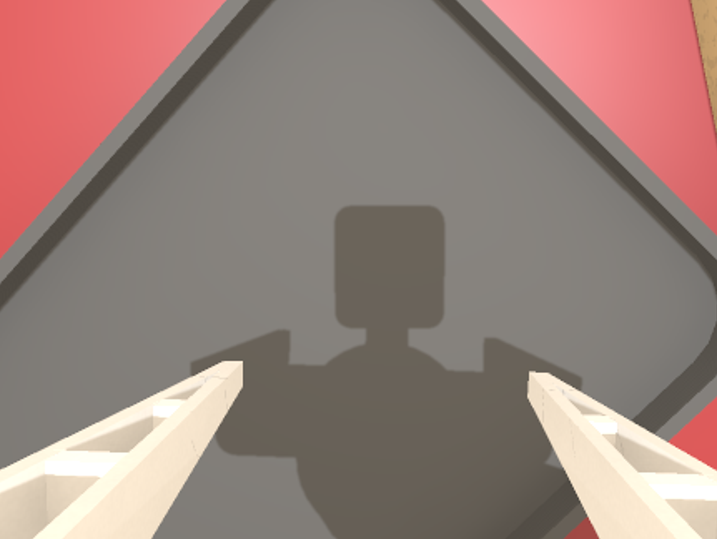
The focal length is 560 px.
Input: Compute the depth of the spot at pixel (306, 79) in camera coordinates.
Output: 19 cm
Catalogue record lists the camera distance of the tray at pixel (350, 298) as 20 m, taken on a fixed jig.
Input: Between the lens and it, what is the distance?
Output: Roughly 20 cm. The 20 m figure must have the wrong number or unit.
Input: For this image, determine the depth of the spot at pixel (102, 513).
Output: 7 cm
